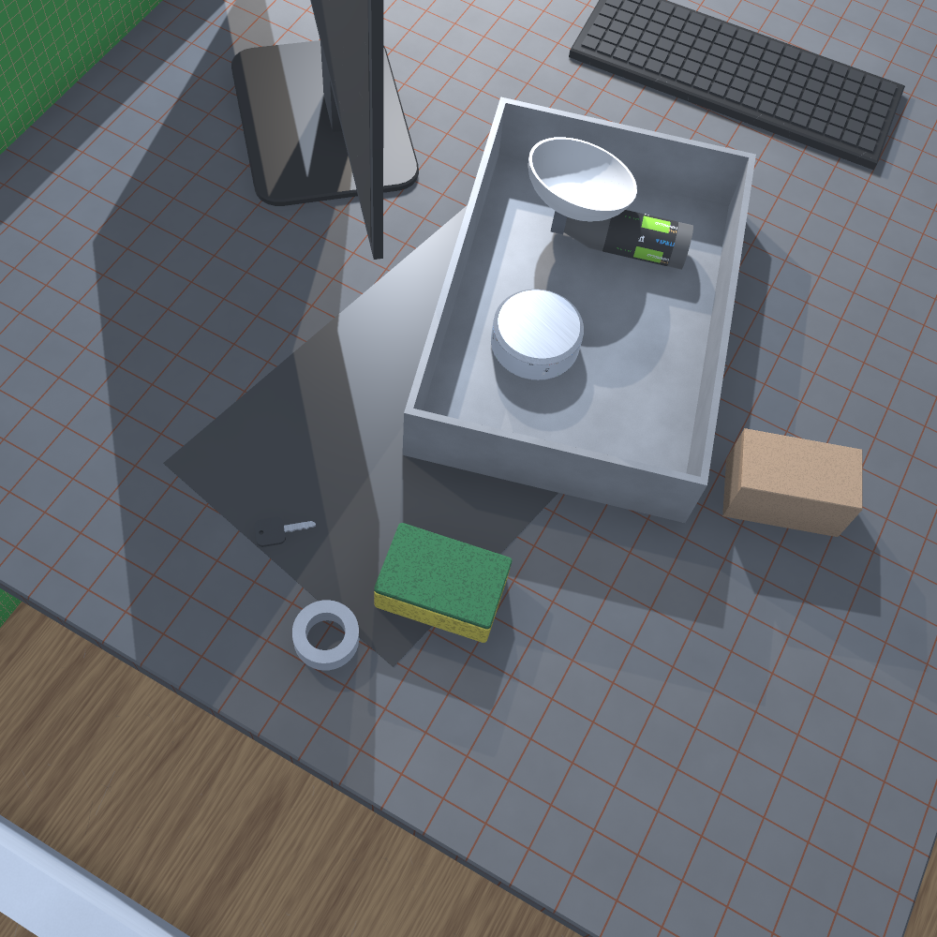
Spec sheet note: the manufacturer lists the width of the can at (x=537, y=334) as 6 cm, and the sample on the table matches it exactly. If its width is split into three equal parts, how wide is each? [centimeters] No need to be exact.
2
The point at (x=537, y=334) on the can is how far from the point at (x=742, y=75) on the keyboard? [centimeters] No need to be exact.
32
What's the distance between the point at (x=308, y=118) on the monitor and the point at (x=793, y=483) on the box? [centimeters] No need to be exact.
45
